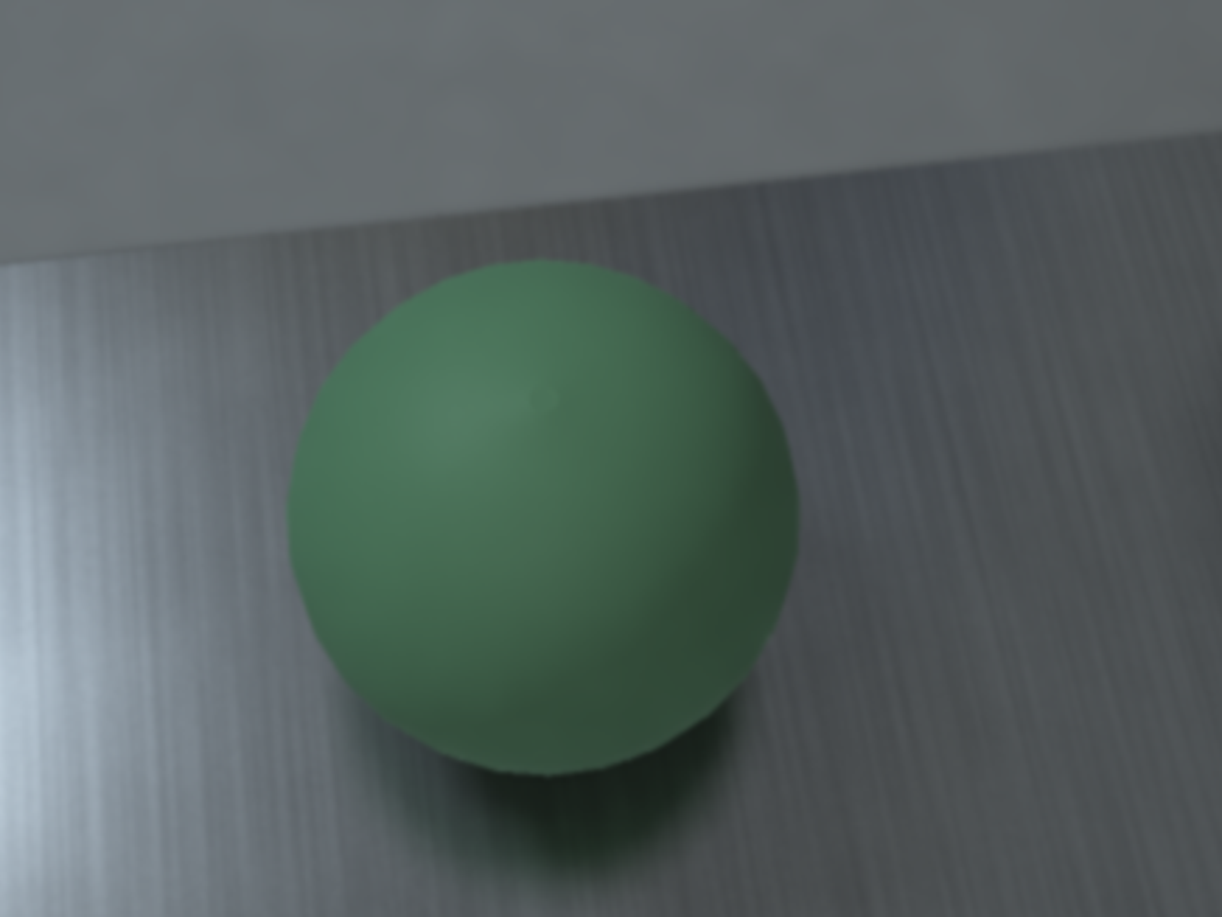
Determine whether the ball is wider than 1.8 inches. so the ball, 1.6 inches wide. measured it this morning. No.
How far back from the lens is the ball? 5.3 inches.
